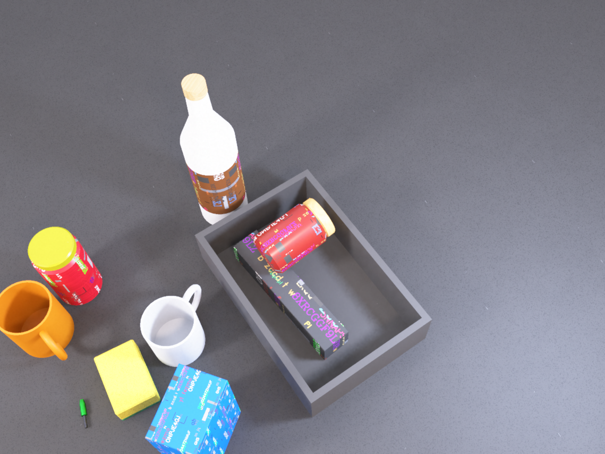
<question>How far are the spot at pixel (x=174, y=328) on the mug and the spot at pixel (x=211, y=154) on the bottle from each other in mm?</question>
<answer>269</answer>
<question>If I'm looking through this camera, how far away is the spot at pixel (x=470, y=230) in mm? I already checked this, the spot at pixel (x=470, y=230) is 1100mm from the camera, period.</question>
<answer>1100</answer>
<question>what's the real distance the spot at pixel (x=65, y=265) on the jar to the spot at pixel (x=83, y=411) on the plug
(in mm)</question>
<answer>207</answer>
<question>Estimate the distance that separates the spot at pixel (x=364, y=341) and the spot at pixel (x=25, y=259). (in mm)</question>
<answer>548</answer>
